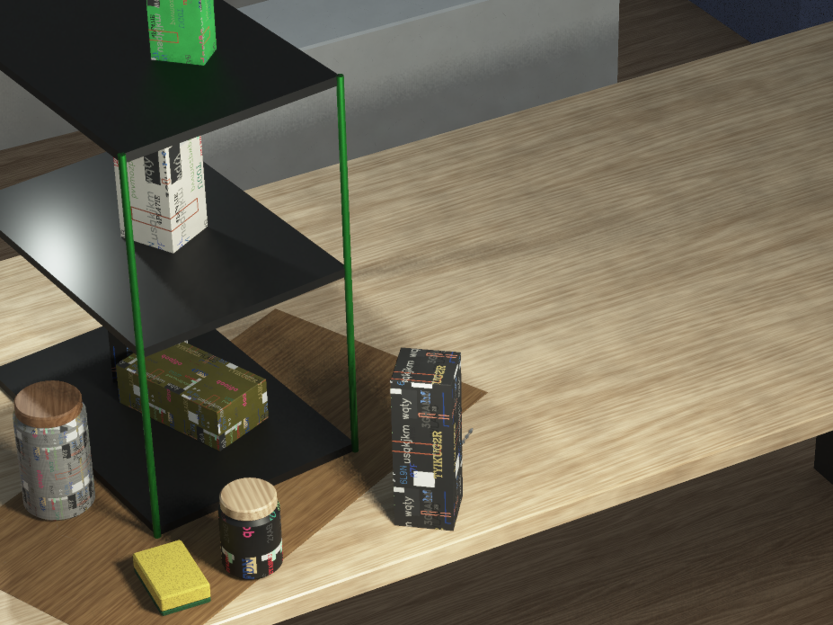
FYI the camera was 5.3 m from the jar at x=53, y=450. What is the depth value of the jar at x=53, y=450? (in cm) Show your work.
Distance = 530.0 cm (from the question)
There's nothing to calculate: the depth is 530.0 cm.
